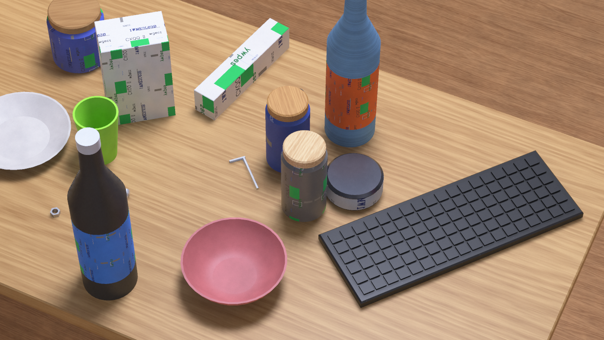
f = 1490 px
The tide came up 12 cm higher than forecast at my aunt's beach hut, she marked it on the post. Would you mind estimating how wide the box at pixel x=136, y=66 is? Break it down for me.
Distance: about 215.1 cm
Edges: (102, 73), (170, 63)
Size in pixels = sqrt((170 - 102)^2 + (73 - 63)^2) = 69 px
Real size = distance * size in pixels / focal length = 215.1 * 69 / 1490 = 10.0 cm
